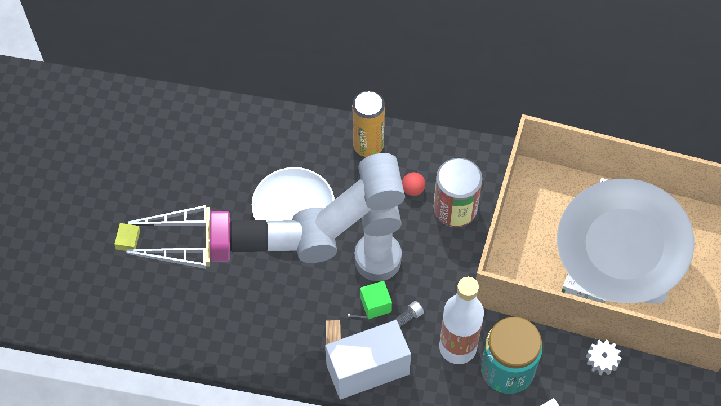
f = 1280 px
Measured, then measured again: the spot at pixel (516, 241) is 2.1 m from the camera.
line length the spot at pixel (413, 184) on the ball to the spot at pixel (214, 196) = 0.33 m
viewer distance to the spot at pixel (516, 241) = 2.1 m
